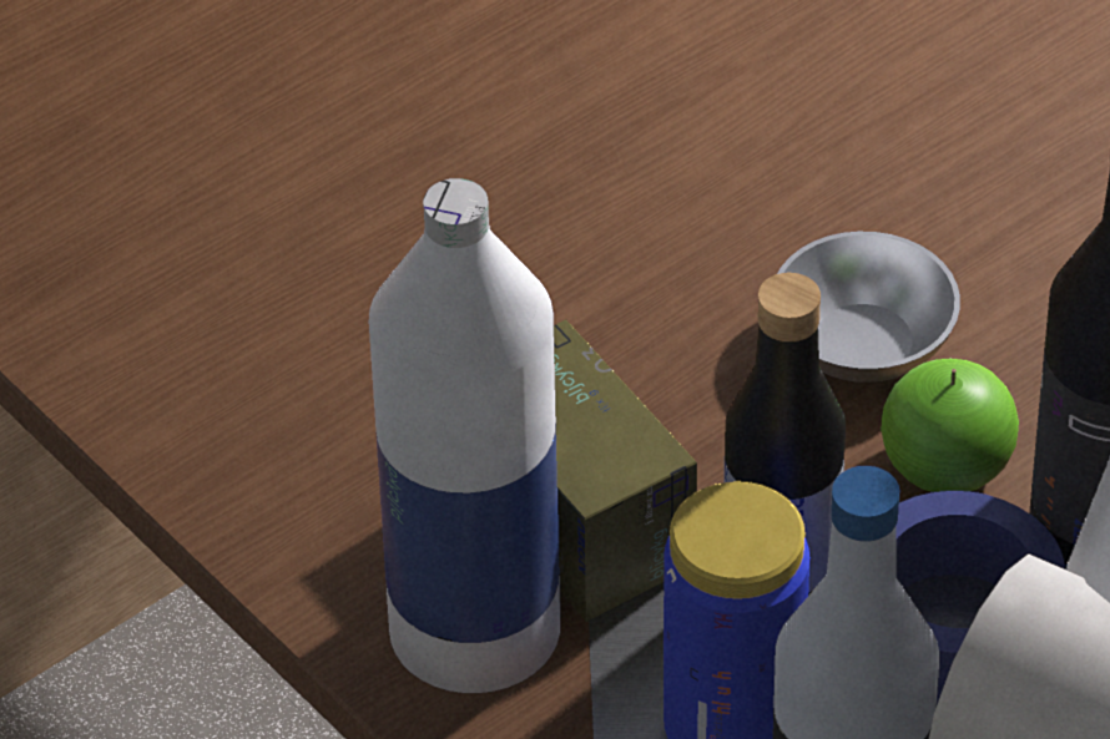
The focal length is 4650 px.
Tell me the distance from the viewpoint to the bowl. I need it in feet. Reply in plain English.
Measured from the camera, the bowl is 8.4ft away.
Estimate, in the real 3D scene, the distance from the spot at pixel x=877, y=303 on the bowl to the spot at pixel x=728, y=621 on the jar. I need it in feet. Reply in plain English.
The distance from the spot at pixel x=877, y=303 on the bowl to the spot at pixel x=728, y=621 on the jar is 1.2ft.
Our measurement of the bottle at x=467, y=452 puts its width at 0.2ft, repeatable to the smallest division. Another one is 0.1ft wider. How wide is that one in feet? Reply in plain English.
It works out to 0.3ft.
